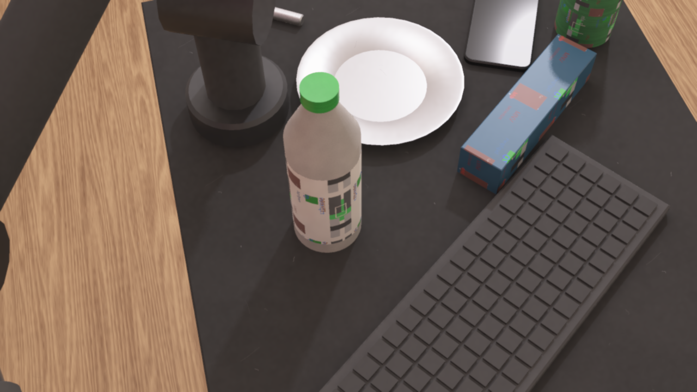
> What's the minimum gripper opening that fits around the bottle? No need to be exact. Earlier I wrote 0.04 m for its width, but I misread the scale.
0.06 m
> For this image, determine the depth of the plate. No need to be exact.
0.91 m
